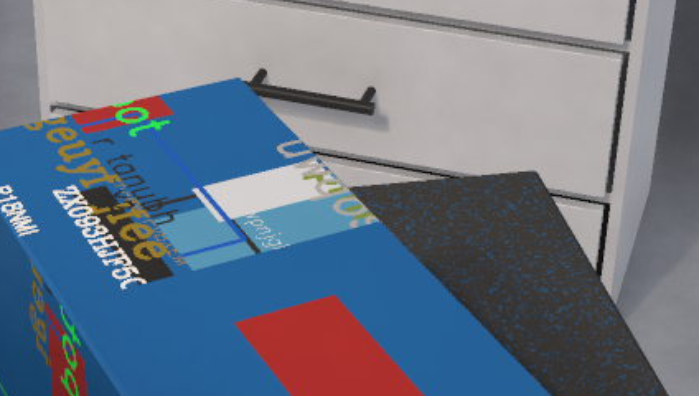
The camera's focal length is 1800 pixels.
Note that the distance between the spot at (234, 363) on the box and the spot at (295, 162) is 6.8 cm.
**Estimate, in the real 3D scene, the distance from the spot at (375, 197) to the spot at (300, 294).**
17.3 cm

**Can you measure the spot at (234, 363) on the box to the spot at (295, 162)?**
6.8 cm

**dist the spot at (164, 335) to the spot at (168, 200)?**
4.4 cm

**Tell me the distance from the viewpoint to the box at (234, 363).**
30.8 cm

